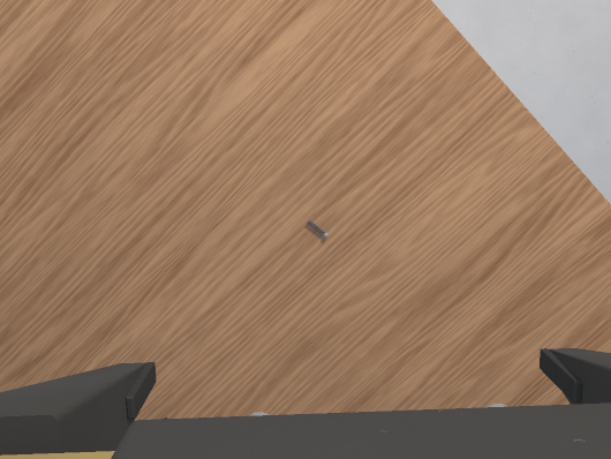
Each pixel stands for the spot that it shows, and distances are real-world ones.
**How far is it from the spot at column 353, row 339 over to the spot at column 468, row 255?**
9.8 cm

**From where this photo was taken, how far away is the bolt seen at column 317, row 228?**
38.9 cm

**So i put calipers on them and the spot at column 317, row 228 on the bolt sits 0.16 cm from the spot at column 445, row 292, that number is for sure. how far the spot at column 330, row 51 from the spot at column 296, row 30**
2.5 cm

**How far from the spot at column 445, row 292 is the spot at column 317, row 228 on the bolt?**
0.16 cm can't be right. It looks like about 9.9 cm.

